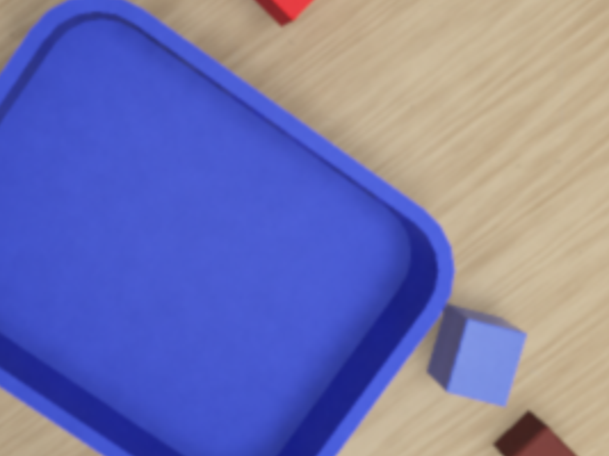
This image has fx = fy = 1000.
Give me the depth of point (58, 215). 0.41 m
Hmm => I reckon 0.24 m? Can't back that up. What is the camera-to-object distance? 0.41 m
